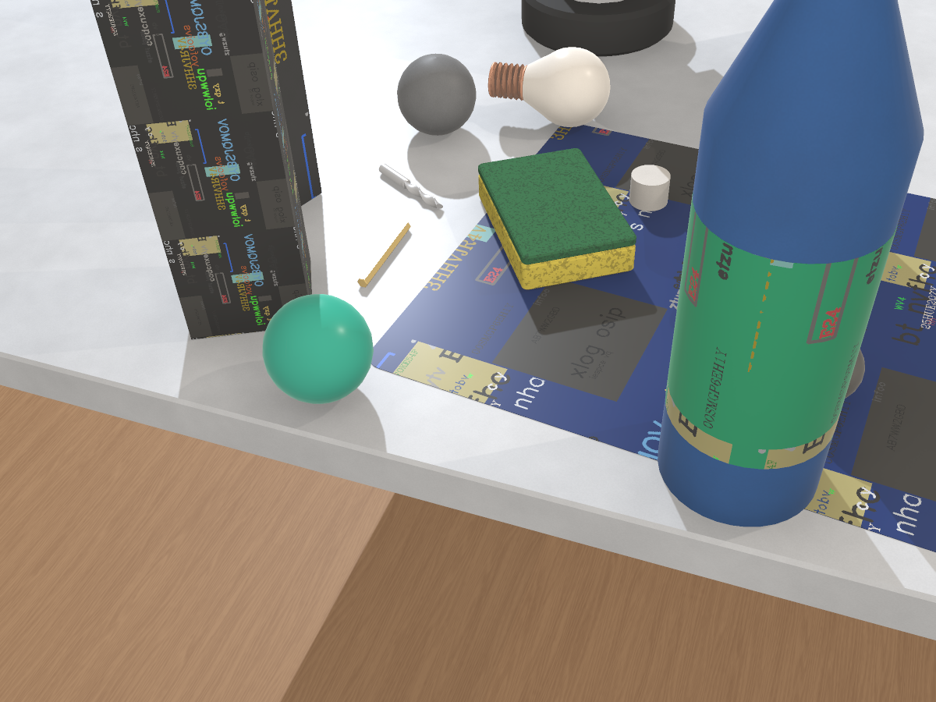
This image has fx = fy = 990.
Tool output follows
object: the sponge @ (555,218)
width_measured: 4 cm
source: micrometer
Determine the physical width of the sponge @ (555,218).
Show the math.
Real size = 4.0 cm (from the question)
So the width is 4.0 cm.
